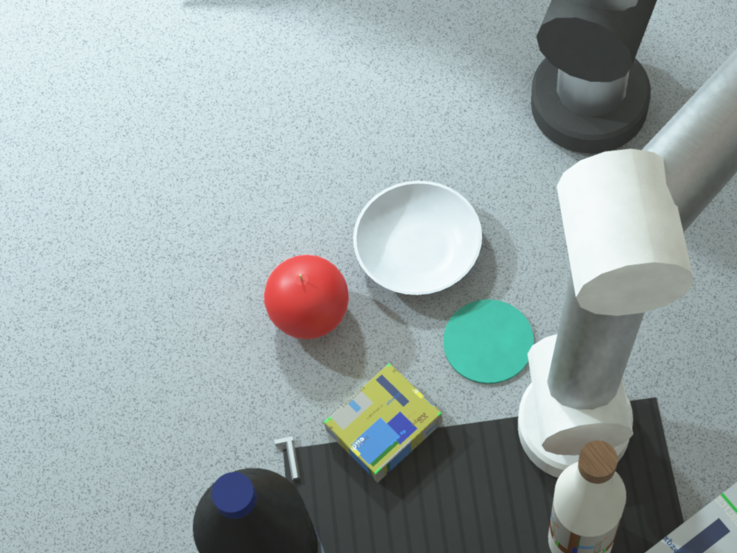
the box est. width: 9 centimeters
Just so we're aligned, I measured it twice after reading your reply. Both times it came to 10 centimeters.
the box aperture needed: 10 centimeters
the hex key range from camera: 146 centimeters
